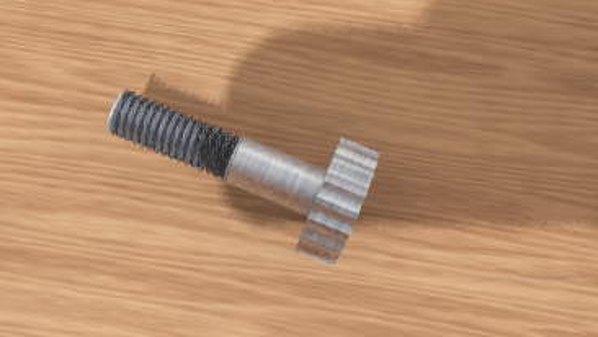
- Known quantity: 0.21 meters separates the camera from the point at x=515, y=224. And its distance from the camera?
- 0.21 meters
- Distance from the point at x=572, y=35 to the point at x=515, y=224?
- 0.06 meters
